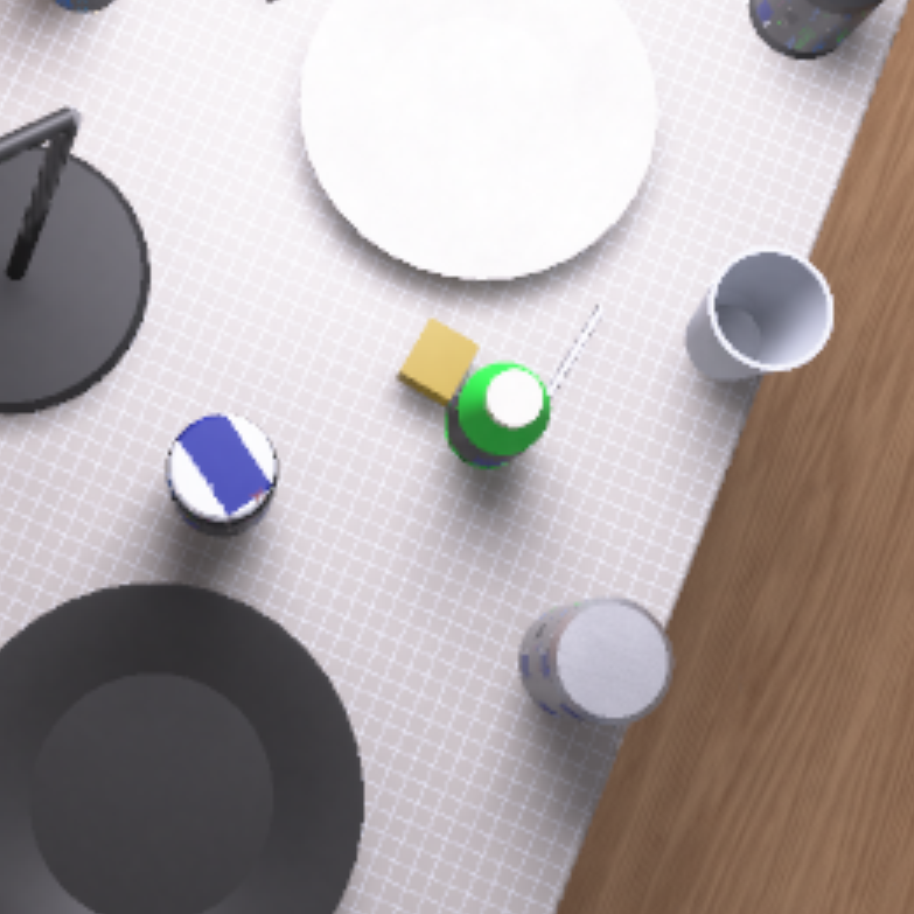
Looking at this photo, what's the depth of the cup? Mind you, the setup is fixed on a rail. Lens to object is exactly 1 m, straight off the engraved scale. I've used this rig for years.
1 m.
